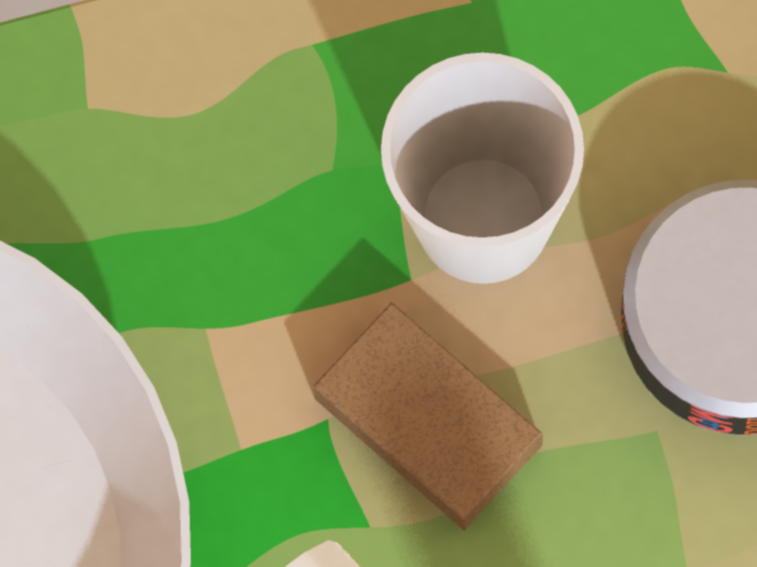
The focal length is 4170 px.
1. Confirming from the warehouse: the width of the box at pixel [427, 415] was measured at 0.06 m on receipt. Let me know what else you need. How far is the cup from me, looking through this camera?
2.06 m.
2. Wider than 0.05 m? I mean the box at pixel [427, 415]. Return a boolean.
True
